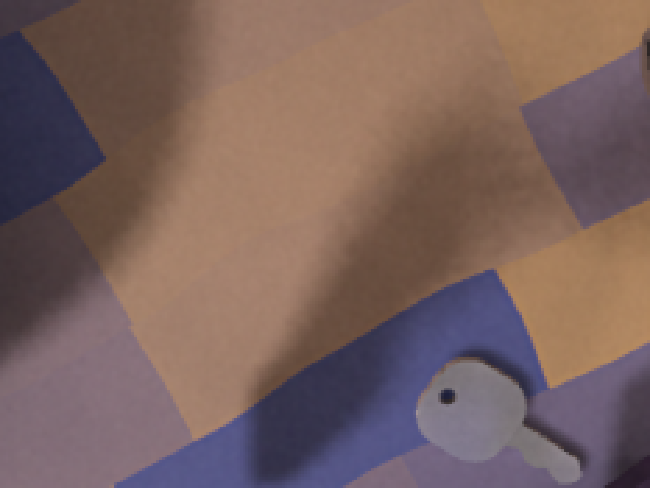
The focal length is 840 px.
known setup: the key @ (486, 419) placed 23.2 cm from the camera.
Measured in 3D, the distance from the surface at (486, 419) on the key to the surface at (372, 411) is 3.3 cm.
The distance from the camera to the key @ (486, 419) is 23.2 cm.
